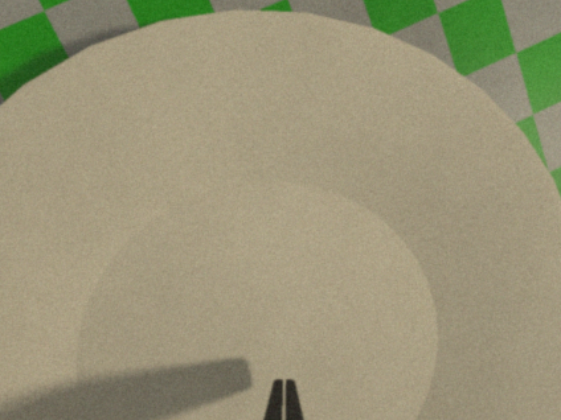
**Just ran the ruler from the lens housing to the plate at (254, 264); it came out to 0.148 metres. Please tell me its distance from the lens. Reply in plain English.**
0.148 metres, as you mentioned.

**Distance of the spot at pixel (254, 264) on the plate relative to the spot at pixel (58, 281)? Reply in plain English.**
I get 0.061 metres.

